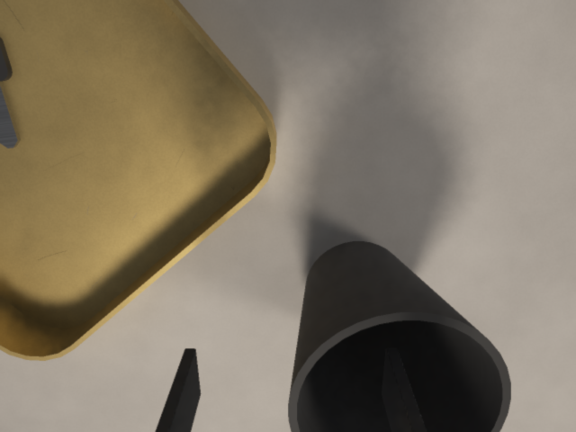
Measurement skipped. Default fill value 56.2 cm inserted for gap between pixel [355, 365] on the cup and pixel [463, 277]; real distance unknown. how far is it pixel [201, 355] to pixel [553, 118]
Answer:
About 21.9 cm
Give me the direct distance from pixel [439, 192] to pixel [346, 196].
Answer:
About 4.6 cm
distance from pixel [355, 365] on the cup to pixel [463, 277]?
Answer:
About 7.6 cm
